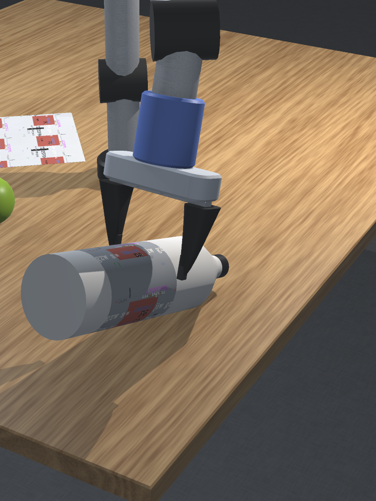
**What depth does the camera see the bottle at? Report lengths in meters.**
1.012 m.

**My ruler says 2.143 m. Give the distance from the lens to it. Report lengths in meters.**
2.143 m.

